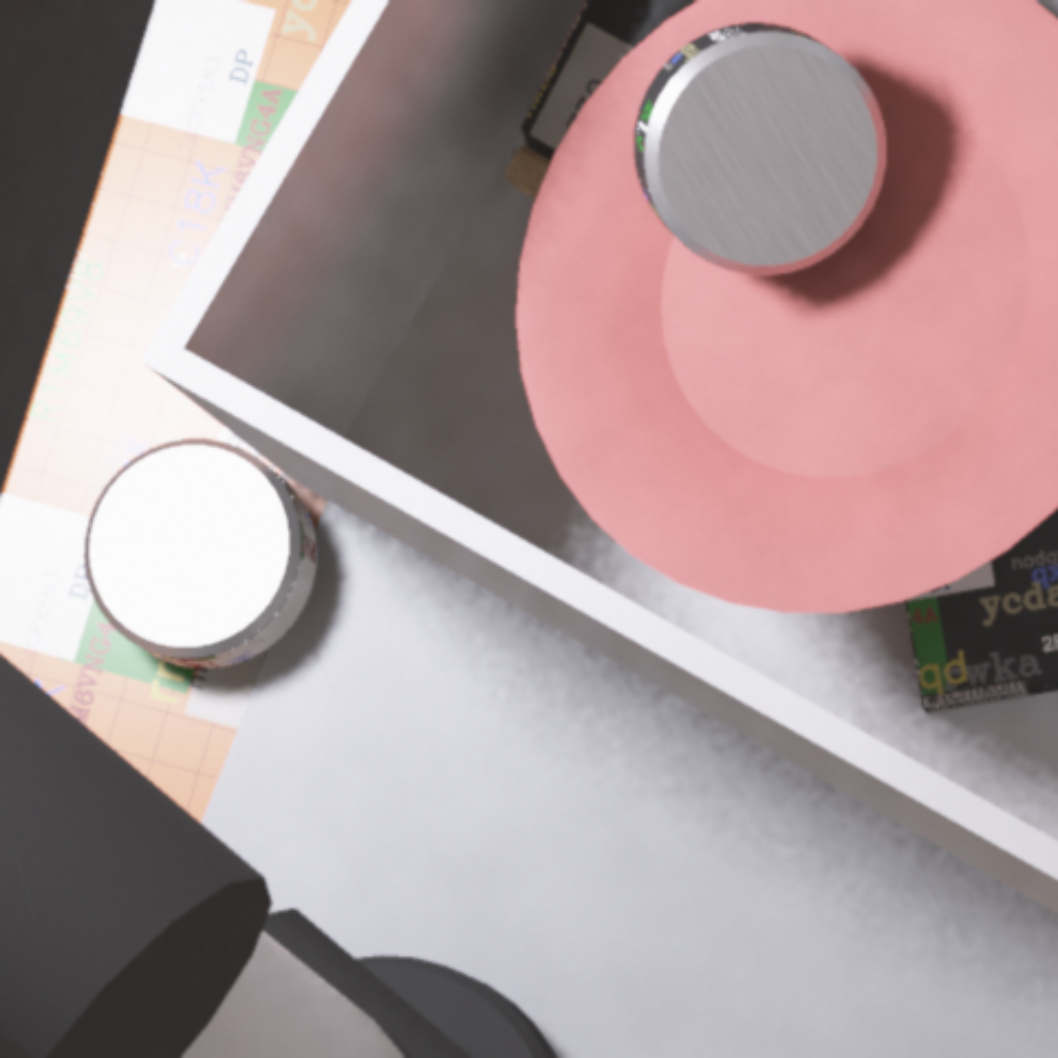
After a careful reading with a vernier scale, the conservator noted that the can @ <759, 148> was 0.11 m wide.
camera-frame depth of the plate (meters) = 2.18
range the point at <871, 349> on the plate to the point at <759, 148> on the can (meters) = 0.11
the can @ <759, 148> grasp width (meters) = 0.11
